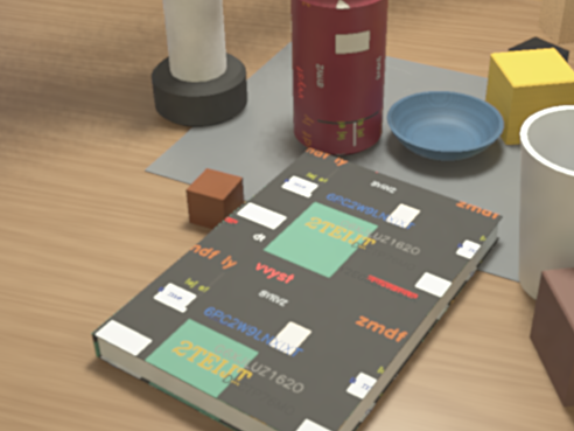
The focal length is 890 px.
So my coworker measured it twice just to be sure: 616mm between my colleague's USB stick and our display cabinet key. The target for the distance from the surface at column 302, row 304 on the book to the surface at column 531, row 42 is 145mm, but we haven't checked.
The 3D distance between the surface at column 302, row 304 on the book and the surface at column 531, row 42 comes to 362mm.
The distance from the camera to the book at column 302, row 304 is 527mm.
